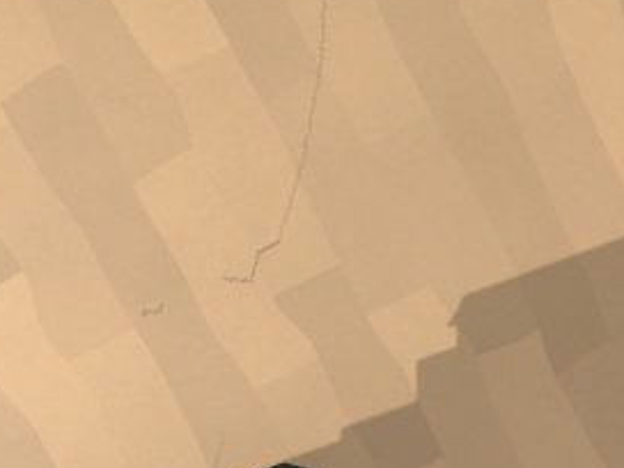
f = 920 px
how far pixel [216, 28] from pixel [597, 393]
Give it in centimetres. 7.2 cm
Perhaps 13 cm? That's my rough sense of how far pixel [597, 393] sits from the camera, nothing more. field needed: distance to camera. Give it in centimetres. 13.1 cm
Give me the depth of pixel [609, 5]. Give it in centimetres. 12.5 cm
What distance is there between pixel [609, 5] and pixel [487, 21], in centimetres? 1.6 cm
